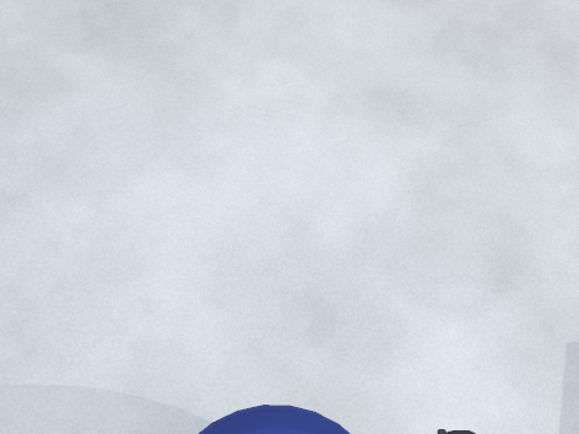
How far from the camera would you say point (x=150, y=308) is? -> 17.3 centimeters.
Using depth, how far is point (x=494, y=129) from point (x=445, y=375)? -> 9.6 centimeters.
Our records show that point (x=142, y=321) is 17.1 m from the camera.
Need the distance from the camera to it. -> About 17.1 centimeters, going by the photo. Is 17.1 m a typo?
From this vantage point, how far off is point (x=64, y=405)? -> 15.9 centimeters.
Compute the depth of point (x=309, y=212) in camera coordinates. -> 19 centimeters.
